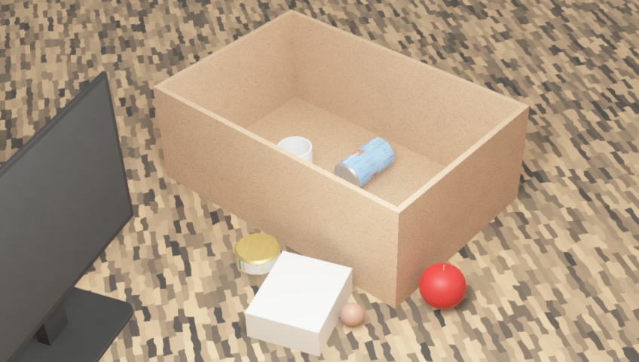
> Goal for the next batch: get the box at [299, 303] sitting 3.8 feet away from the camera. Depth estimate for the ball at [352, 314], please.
5.3 feet
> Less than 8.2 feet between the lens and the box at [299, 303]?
Yes
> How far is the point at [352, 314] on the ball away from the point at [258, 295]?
0.5 feet
